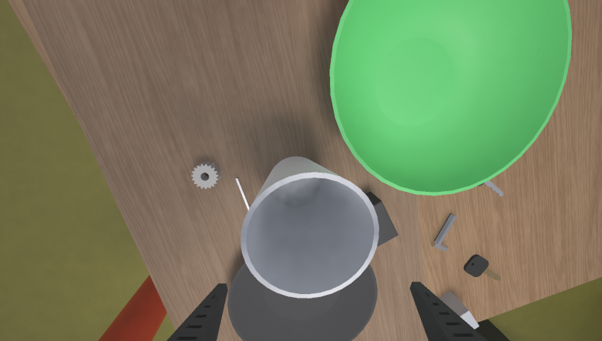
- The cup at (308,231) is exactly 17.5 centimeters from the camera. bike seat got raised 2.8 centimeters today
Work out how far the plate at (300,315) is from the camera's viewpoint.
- 24 centimeters
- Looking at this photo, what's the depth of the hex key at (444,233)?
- 23.1 centimeters
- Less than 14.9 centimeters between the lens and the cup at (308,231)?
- No
